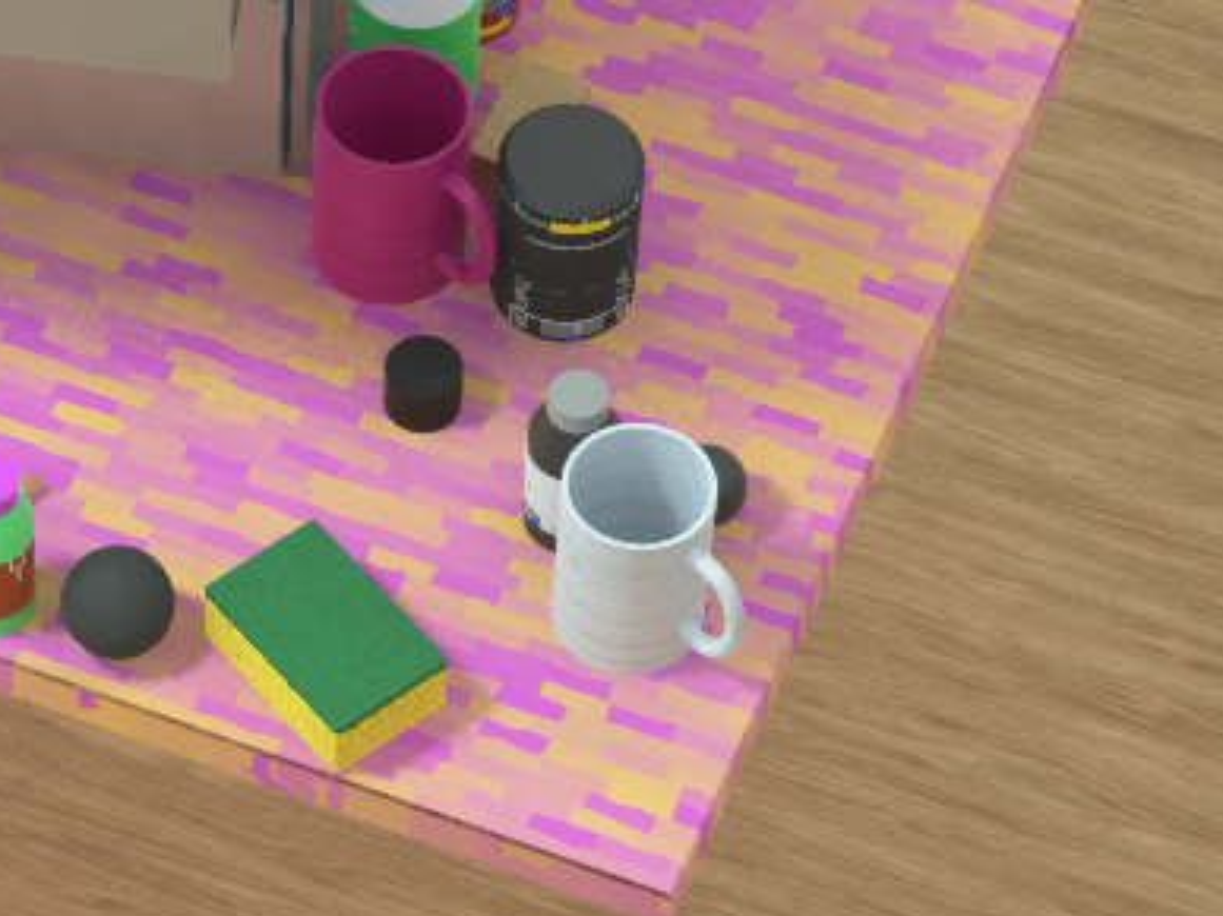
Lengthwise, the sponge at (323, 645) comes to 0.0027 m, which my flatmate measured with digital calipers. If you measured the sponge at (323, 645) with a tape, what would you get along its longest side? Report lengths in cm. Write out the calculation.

0.0027 m can't be right, so I'll go by the picture.
Depth: about 367.0 cm
Opposite edges: (247, 561), (404, 730)
Size in the image = sqrt((404 - 247)^2 + (730 - 561)^2) = 231 px
Focal length: about 7460 px
Real size = depth * size in the image / focal length = 367.0 * 231 / 7460 = 11.4 cm
